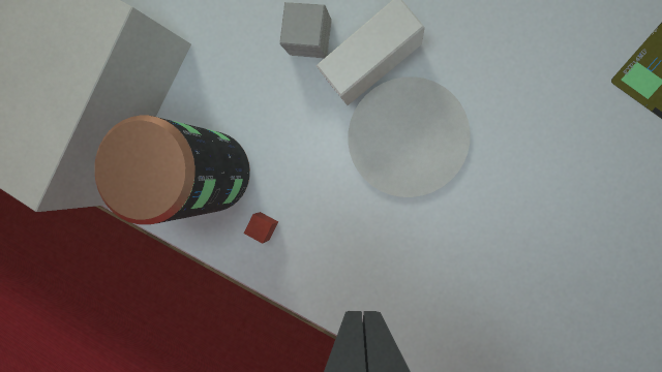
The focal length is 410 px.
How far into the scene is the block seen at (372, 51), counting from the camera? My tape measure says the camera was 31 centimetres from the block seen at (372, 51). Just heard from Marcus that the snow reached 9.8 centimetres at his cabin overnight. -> 31 centimetres
